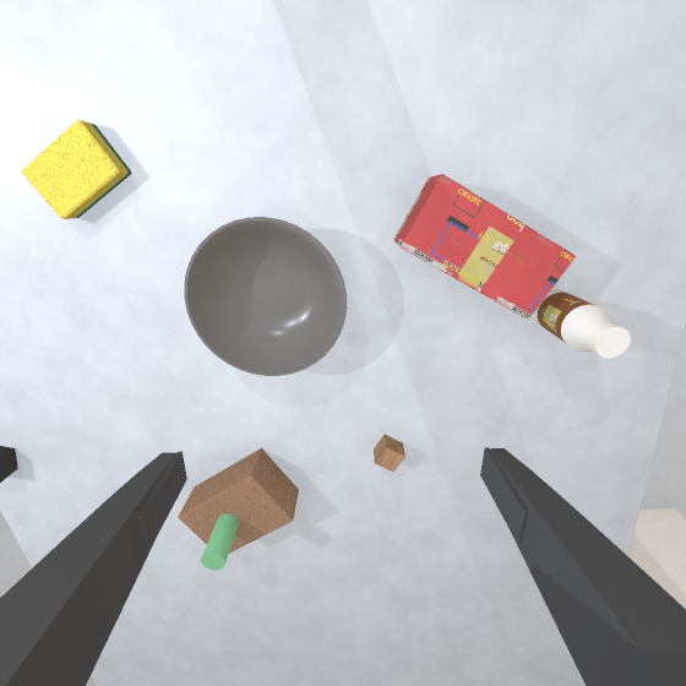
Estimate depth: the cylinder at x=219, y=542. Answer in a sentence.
It's roughly 45.2 cm from the lens.
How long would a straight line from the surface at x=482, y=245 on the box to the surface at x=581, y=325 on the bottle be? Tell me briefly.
Close to 12.1 cm.
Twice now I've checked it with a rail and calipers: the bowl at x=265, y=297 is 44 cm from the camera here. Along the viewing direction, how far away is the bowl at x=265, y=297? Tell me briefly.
Depth: 44 cm.
